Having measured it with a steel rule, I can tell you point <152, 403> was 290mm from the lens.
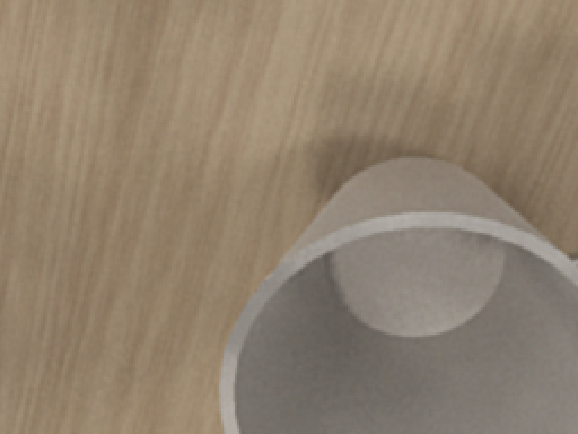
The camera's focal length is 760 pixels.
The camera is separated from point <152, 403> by 290mm.
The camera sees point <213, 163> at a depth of 253mm.
